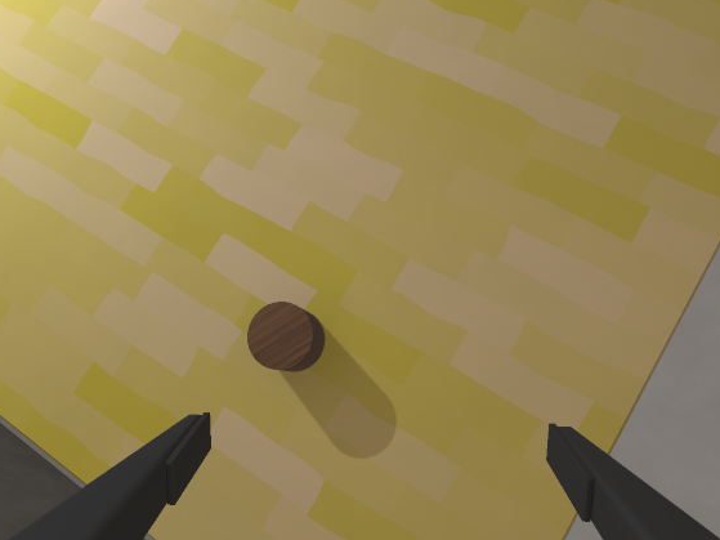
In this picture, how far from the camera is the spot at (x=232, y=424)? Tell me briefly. The distance from the camera to the spot at (x=232, y=424) is 360mm.
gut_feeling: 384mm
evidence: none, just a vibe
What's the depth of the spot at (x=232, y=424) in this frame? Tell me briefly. The camera is separated from the spot at (x=232, y=424) by 360mm.
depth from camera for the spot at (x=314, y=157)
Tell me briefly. The range from the camera to the spot at (x=314, y=157) is 391mm.
